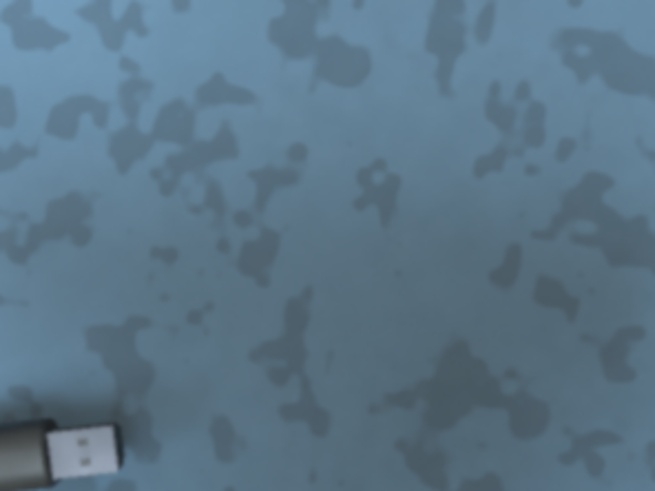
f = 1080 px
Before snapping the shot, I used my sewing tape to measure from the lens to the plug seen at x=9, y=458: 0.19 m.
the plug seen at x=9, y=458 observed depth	0.19 m
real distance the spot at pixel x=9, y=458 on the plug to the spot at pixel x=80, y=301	0.033 m
